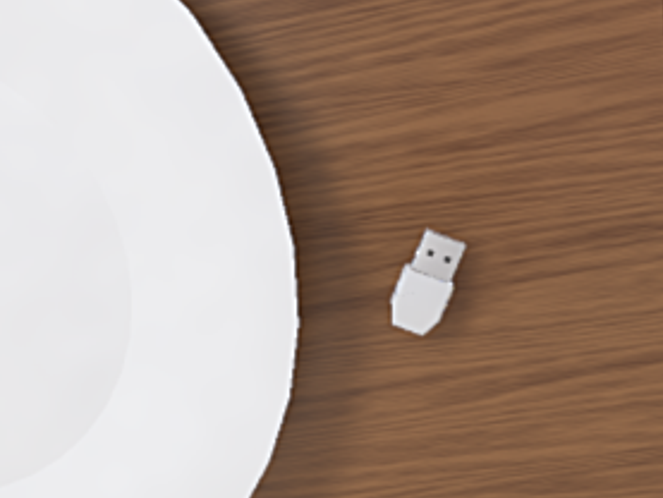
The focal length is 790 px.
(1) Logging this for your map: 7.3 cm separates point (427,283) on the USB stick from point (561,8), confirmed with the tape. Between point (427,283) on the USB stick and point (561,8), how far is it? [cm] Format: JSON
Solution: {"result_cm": 7.3}
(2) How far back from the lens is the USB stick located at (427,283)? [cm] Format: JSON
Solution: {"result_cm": 20.4}
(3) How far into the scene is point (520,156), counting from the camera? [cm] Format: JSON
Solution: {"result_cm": 20.4}
